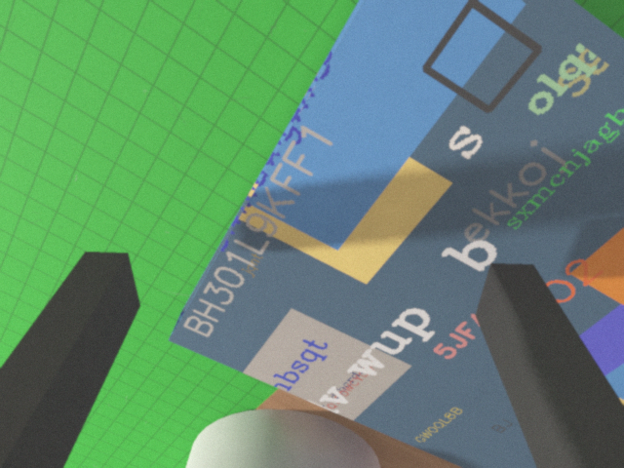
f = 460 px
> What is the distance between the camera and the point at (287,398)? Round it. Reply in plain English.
Maybe 22 cm.
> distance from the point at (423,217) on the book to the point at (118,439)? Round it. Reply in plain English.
Somewhere around 21 cm.
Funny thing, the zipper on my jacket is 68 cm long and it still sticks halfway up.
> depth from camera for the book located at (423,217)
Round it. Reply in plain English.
I'd estimate 14 cm.
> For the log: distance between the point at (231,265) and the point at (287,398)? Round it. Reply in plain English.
~9 cm
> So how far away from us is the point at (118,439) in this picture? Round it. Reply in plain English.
About 25 cm.
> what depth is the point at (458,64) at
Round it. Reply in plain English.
Estimated at 12 cm.
